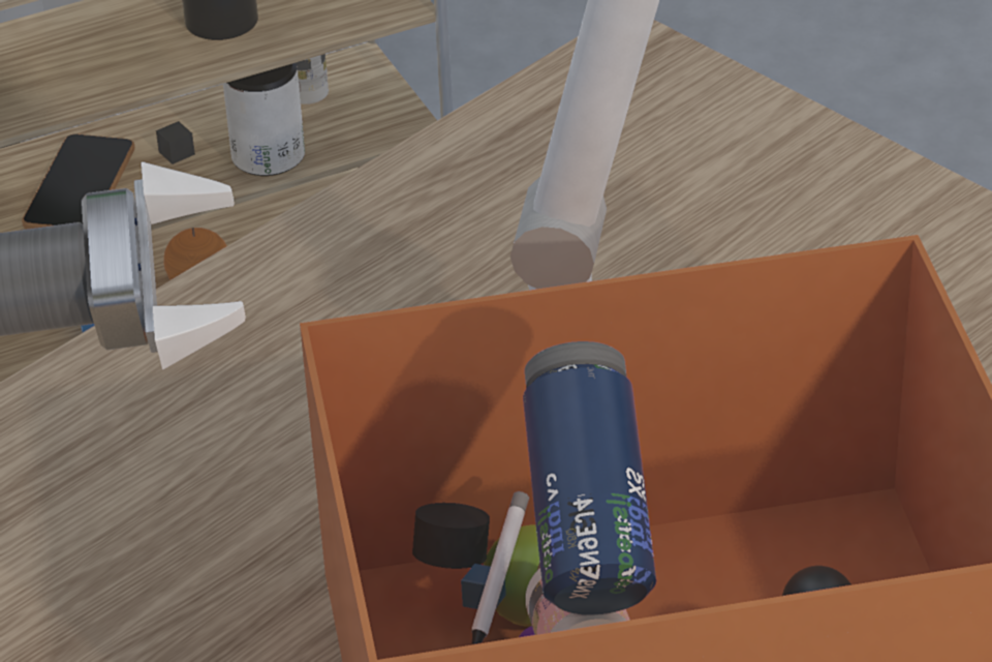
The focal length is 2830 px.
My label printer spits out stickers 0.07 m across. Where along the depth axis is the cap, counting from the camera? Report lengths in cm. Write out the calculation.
True size ≈ 4.8 cm
Edge pixels: (413, 532), (487, 538)
Size in the image = √((487 - 413)² + (538 - 532)²) = 74 px
Distance = focal length × true size / size in the image = 2830 × 4.8 / 74 = 183.6 cm
